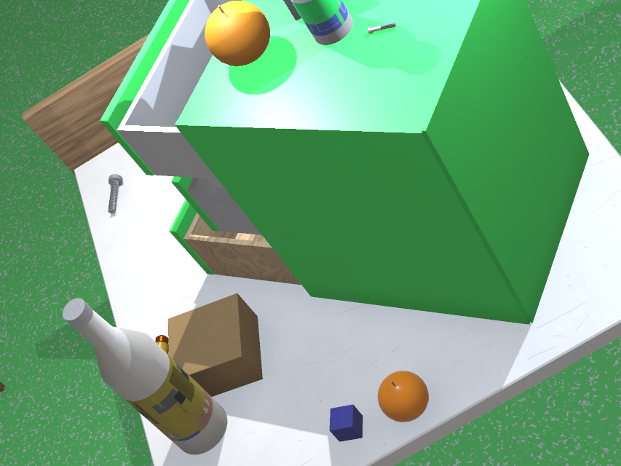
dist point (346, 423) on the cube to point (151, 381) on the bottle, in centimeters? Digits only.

24

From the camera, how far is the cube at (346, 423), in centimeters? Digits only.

143

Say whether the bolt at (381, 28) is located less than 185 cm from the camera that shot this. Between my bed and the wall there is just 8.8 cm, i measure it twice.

Yes

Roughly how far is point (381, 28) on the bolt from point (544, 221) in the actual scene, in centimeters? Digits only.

33

